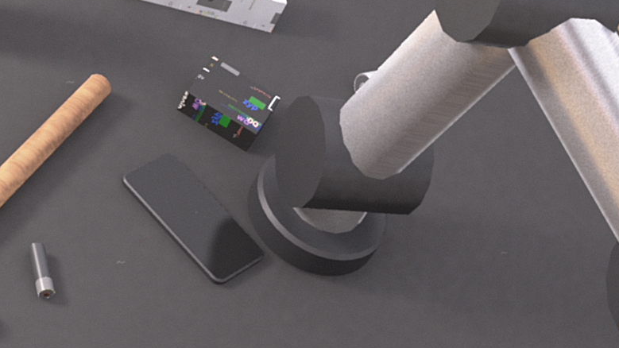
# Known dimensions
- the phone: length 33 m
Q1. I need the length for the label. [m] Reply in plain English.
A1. It looks closer to 0.14 m, so I'd double-check that 33 m.

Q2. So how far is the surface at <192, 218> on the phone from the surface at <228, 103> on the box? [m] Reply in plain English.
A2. The distance is about 0.15 m.

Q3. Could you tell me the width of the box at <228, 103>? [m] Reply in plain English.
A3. It's about 0.08 m across.

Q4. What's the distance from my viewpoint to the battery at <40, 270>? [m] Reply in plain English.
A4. The battery at <40, 270> sits about 1.28 m away.

